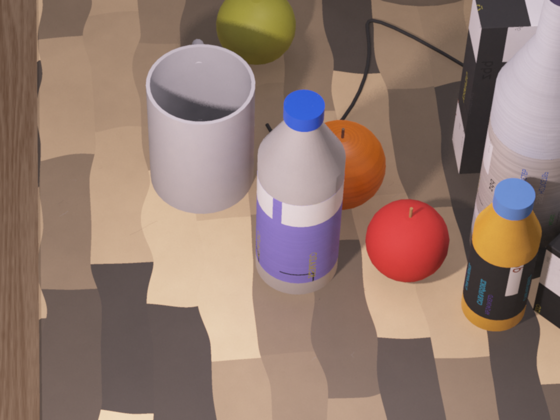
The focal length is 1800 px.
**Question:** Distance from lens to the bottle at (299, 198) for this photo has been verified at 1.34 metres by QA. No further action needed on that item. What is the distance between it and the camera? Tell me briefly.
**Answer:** The bottle at (299, 198) sits 1.34 metres from the camera.

